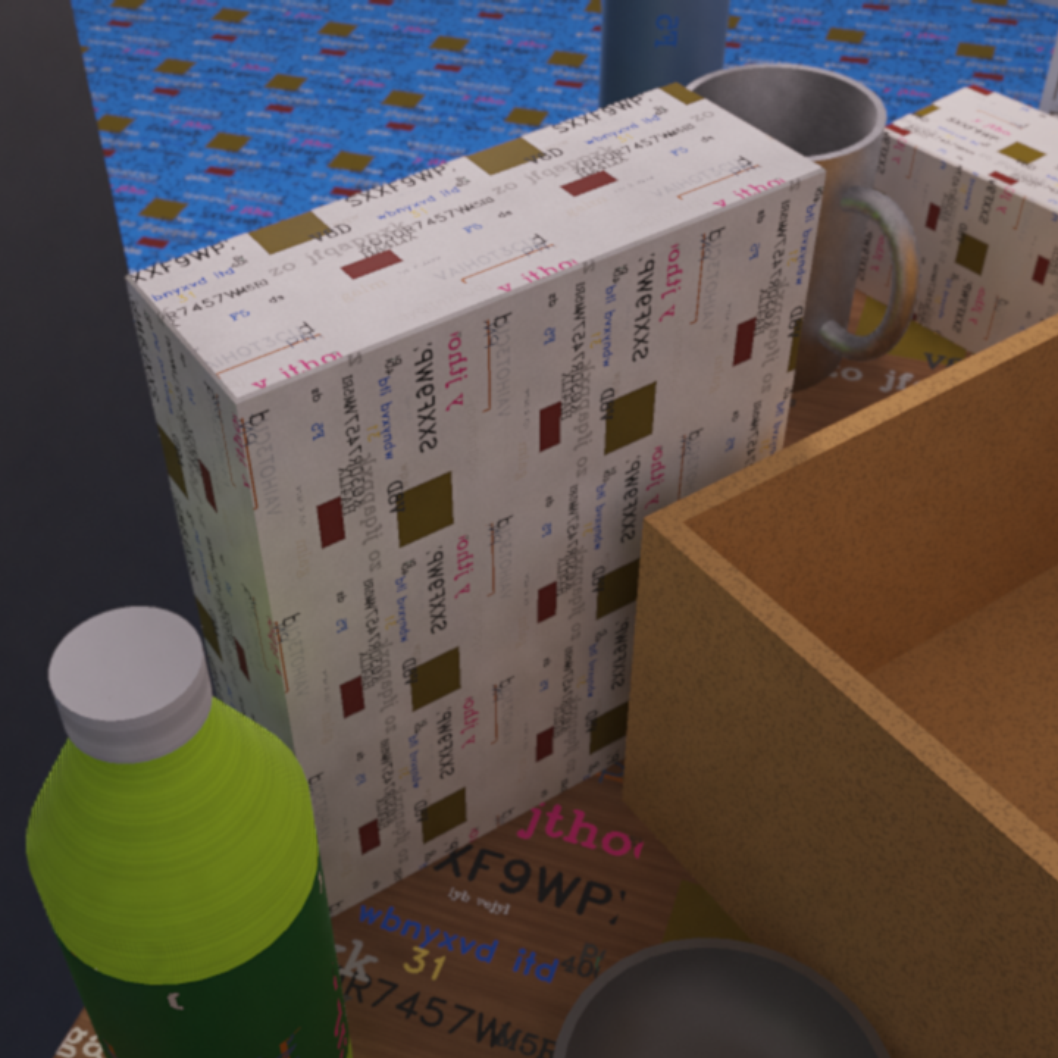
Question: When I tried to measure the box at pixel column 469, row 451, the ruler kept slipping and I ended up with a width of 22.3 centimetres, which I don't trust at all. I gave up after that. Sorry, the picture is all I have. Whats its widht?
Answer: 17.3 centimetres

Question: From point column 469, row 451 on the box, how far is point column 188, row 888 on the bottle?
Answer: 12 centimetres

